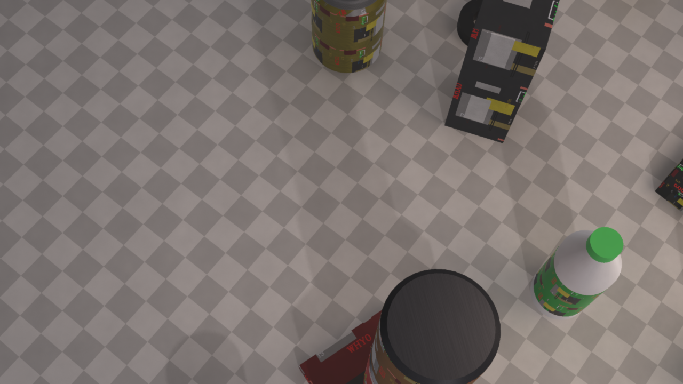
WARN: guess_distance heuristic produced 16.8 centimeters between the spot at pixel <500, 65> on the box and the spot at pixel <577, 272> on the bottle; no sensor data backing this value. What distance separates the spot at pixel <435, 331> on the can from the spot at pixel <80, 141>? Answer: about 59.9 centimeters
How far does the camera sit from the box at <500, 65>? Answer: about 82.9 centimeters
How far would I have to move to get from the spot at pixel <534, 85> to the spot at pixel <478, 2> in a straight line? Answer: about 12.4 centimeters
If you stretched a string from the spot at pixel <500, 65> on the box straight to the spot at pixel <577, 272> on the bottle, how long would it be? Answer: about 21.8 centimeters
